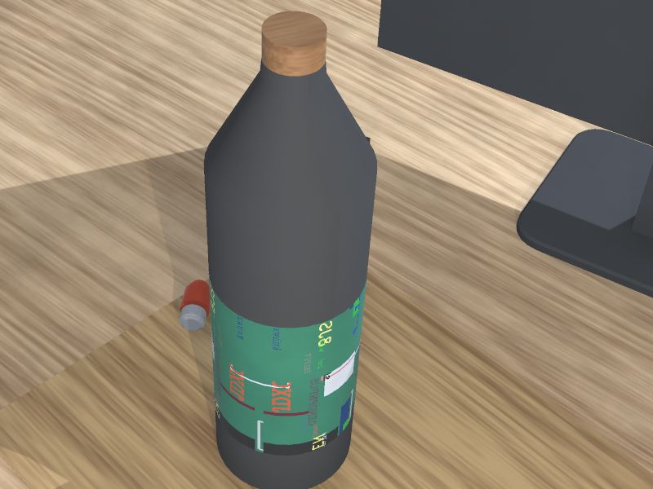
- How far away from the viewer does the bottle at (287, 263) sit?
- That's 53.7 cm.
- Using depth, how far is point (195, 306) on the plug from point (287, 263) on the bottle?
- ~23.9 cm
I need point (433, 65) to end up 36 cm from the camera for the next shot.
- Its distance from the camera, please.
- It's roughly 89.3 cm from the lens.
